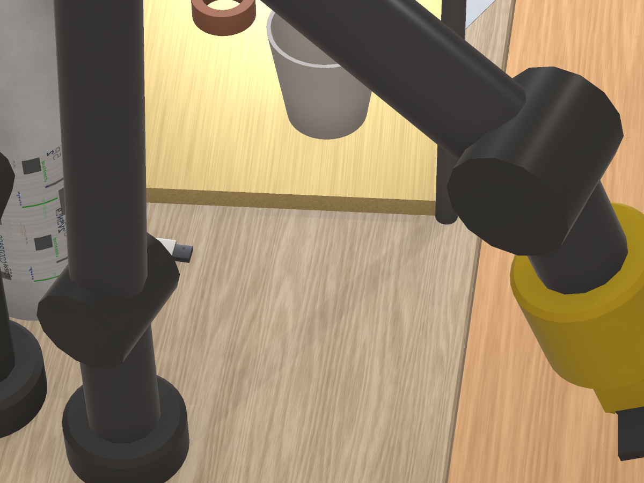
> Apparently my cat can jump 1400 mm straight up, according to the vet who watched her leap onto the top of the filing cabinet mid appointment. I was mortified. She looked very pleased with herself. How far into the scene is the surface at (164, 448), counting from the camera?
The z-distance from the camera to the surface at (164, 448) is 1472 mm.
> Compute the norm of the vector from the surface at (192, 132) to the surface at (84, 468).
Taking depth into account, the surface at (192, 132) and the surface at (84, 468) are 301 mm apart.
